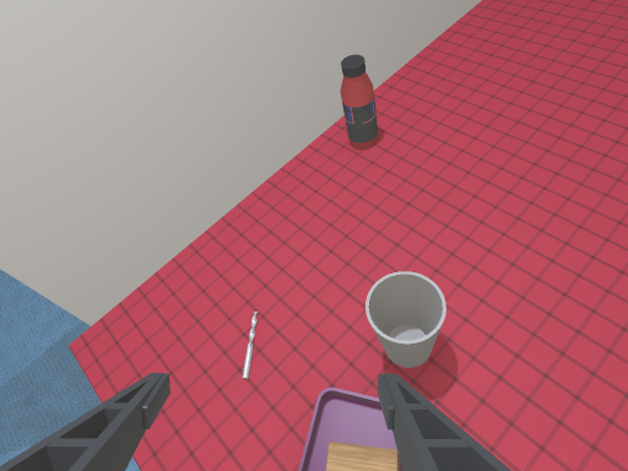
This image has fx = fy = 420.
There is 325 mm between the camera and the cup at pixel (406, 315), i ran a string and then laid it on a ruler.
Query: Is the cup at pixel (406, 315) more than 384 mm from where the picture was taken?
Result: No
